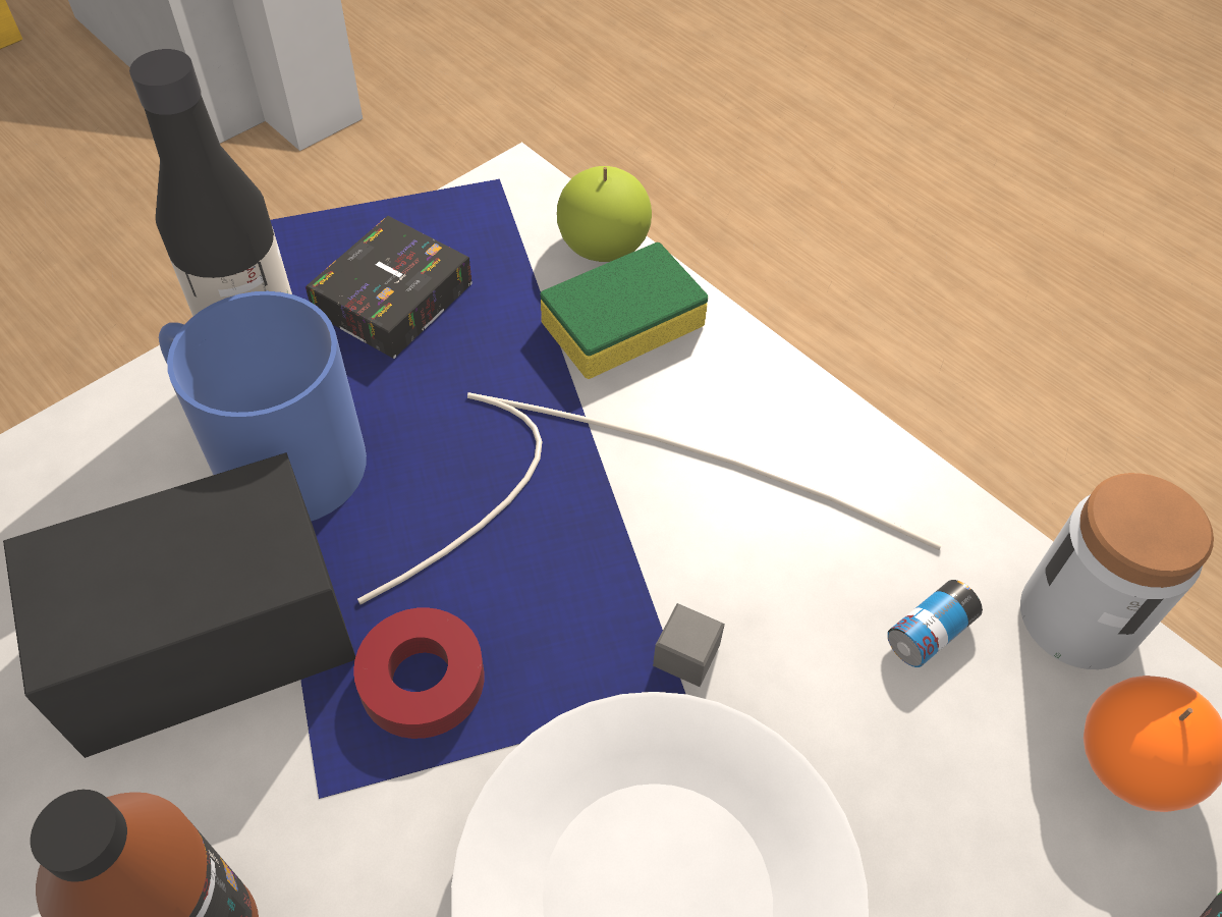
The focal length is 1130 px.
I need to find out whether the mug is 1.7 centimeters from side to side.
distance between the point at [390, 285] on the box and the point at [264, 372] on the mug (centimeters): 11.1
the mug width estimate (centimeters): 8.8
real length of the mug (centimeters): 13.7
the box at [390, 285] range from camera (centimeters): 75.7
